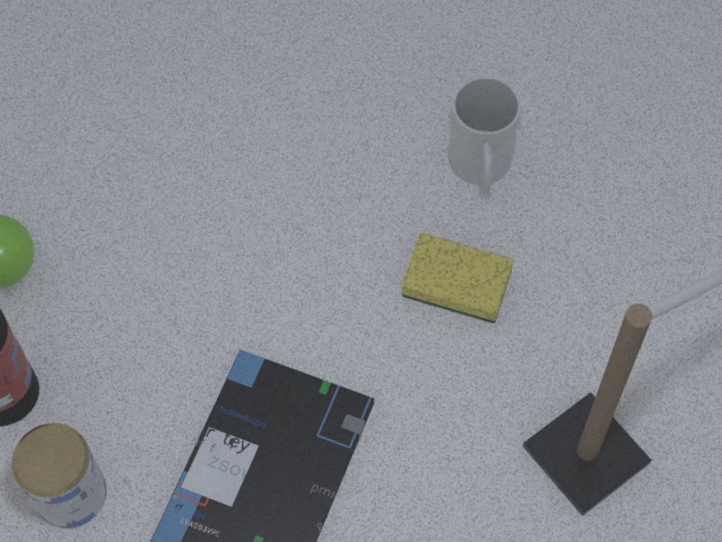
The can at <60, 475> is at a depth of 1.4 meters.
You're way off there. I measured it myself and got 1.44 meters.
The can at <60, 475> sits 1.44 meters from the camera.
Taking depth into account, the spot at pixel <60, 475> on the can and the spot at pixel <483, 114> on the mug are 0.63 meters apart.
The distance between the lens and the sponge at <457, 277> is 1.62 meters.
